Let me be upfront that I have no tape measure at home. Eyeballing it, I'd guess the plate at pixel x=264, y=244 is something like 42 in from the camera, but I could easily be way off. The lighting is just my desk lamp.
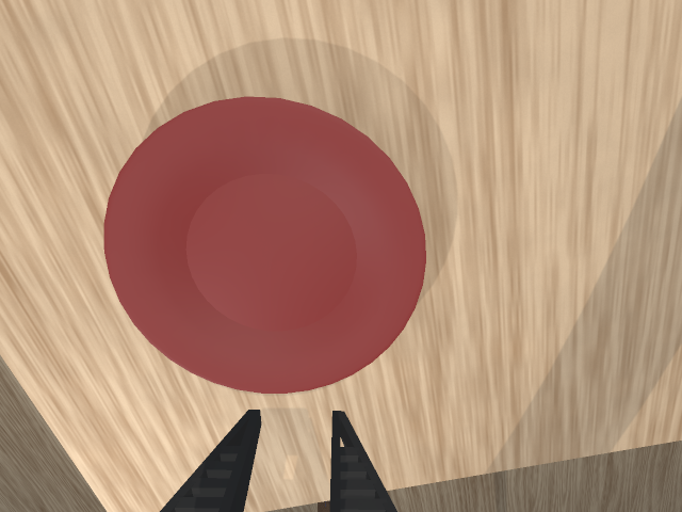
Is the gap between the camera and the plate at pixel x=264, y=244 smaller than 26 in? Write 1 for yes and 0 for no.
1
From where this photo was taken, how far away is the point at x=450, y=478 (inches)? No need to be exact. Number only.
13
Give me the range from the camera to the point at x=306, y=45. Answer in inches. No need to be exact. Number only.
8
